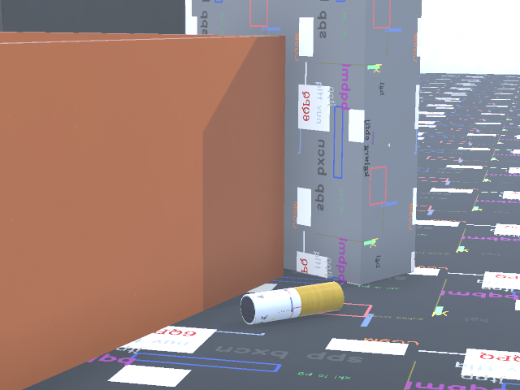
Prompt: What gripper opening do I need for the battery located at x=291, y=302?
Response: 17 millimetres

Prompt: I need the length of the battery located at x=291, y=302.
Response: 67 millimetres

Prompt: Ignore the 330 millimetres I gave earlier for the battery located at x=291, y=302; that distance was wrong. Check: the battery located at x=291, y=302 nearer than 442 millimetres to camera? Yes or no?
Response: no

